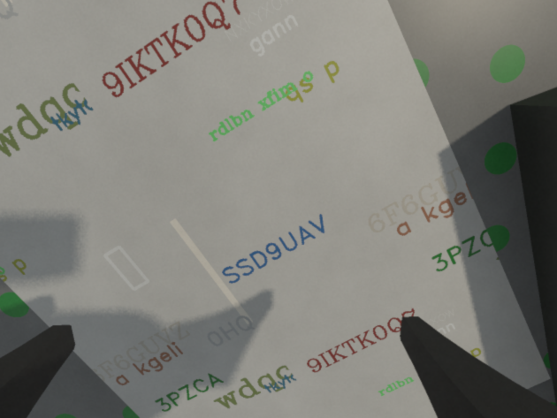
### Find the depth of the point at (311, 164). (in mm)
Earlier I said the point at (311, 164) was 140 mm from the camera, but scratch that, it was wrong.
147 mm.

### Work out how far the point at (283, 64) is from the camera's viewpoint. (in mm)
133 mm.

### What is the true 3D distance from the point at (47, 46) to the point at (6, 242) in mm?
90 mm.

